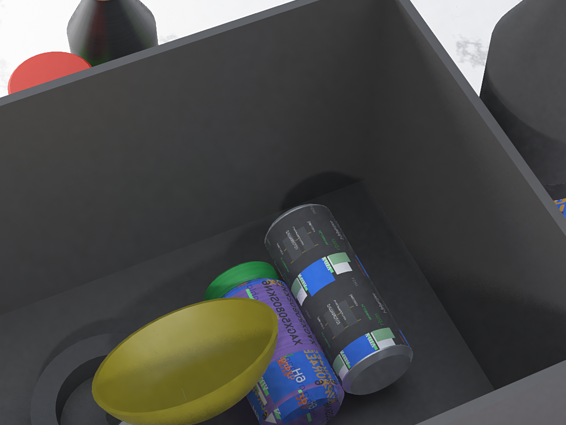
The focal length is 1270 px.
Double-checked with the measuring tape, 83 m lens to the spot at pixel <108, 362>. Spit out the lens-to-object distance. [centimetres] About 83.1 centimeters, going by the photo. Is 83 m a typo?
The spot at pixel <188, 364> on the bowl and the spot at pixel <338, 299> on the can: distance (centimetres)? Roughly 10.9 centimeters in a straight line.
